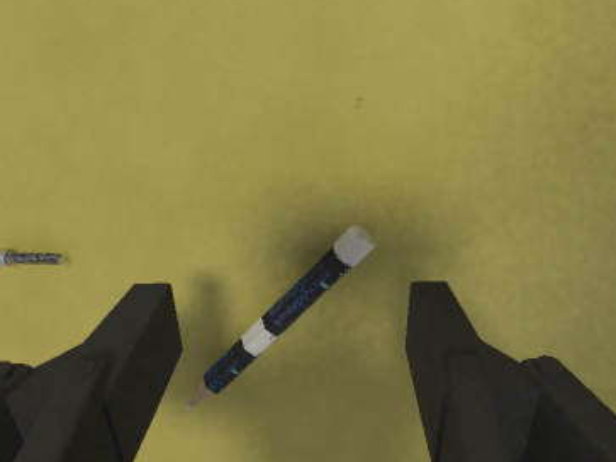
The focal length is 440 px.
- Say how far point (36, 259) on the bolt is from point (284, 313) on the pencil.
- roughly 8.6 cm
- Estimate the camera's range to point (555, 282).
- It's about 15.4 cm away.
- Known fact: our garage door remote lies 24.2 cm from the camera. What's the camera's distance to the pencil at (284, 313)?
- Around 15.6 cm.
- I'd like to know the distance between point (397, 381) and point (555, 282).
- About 7.2 cm.
